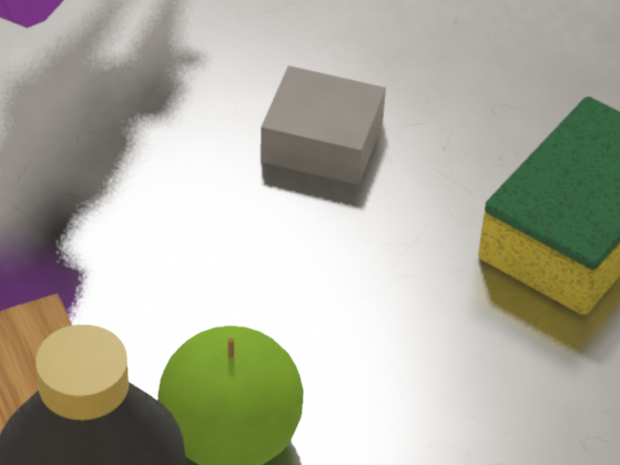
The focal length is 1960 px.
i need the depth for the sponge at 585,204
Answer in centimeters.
88.4 centimetres
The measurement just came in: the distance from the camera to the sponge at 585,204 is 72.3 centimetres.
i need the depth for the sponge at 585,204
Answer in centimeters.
72.3 centimetres
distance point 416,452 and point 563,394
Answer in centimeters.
6 centimetres
